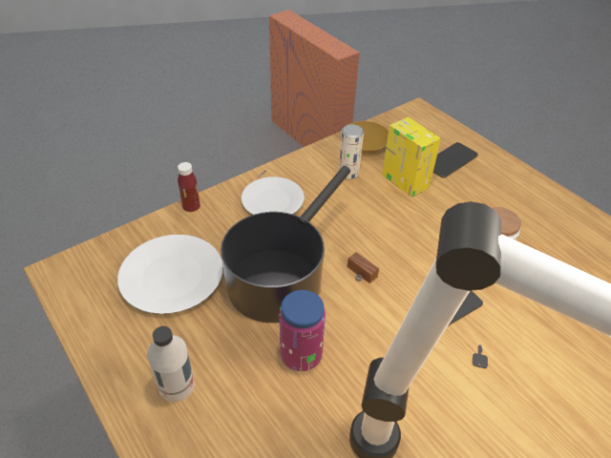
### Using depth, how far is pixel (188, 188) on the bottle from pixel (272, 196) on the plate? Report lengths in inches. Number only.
8.1

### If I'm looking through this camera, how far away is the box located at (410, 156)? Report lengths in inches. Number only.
50.4

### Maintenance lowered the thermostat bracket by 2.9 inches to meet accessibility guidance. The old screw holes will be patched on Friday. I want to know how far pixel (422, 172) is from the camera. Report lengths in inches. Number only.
51.2

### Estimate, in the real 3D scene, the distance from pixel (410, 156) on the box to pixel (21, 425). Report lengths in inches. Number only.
62.6

